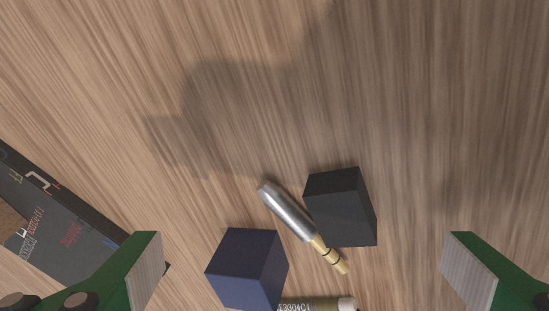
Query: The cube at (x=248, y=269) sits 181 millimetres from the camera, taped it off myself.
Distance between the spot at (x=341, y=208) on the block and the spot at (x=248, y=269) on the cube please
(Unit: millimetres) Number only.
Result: 76
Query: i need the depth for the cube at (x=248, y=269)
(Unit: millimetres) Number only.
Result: 181
